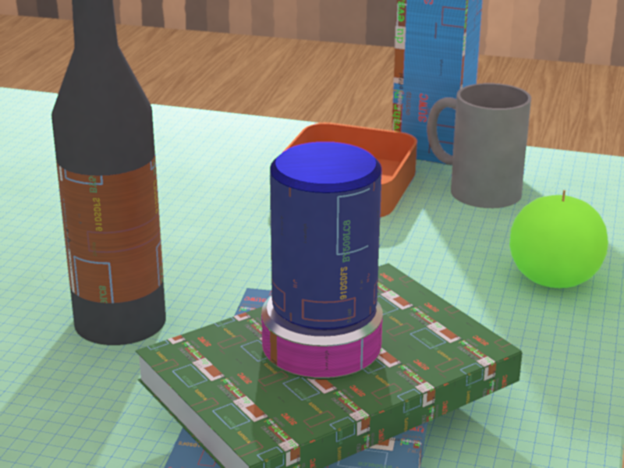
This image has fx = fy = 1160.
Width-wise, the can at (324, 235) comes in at 72 mm.
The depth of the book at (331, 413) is 757 mm.
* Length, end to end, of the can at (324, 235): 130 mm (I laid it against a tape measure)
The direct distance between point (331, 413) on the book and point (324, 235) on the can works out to 121 mm.
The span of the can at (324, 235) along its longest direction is 130 mm.
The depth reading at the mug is 1143 mm.
